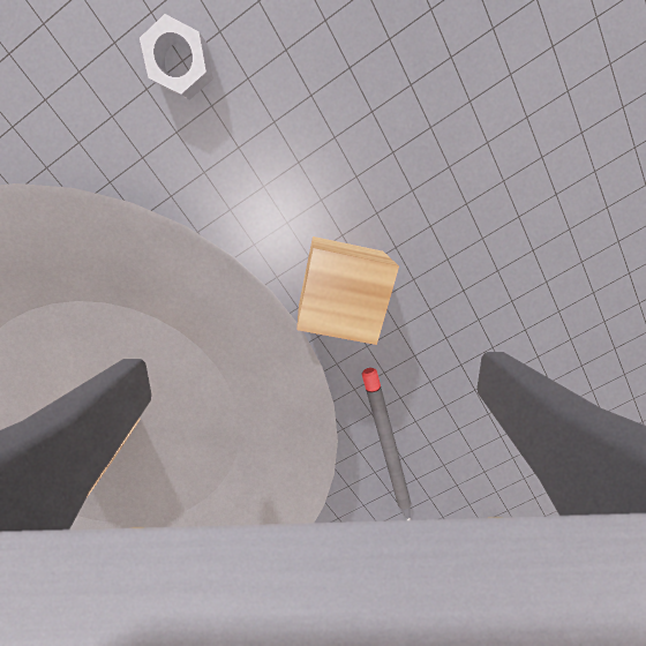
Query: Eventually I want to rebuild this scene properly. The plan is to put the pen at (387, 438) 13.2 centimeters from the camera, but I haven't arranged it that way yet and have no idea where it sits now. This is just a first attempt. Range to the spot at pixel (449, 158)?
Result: 14.7 centimeters.
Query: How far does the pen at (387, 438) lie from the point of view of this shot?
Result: 18.3 centimeters.
